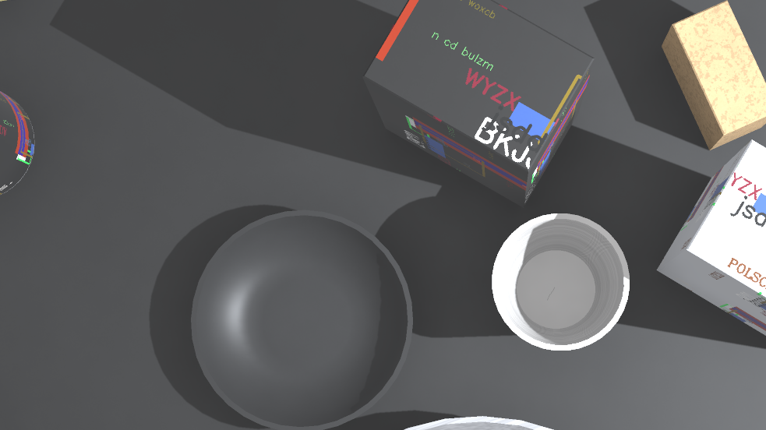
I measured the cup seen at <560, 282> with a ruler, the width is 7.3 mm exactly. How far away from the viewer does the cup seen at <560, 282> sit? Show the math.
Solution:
7.3 mm can't be right, so I'll go by the picture.
Real size ≈ 7.3 cm
Edge pixels: (492, 281), (629, 281)
Size in the image = 629 - 492 = 137 px
Focal length ≈ 1660 px
Depth = focal length · real size / size in the image = 1660 · 7.3 / 137 = 88.5 cm
